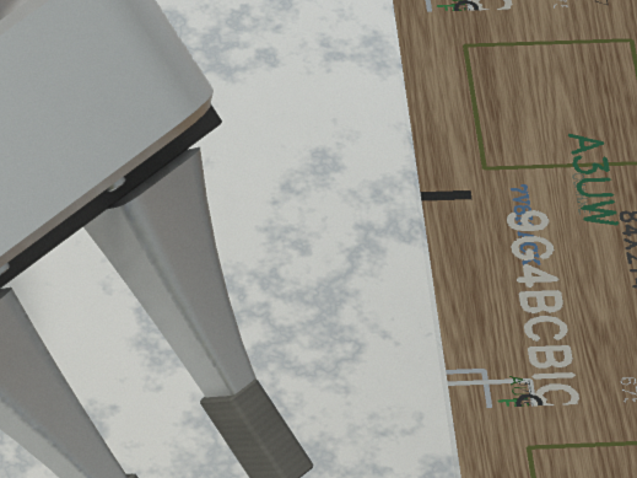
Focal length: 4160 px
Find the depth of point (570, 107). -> roughly 2426 mm
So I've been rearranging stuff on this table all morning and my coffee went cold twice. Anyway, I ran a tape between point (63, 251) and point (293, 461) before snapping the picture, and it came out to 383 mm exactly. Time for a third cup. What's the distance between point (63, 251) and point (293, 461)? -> 383 mm
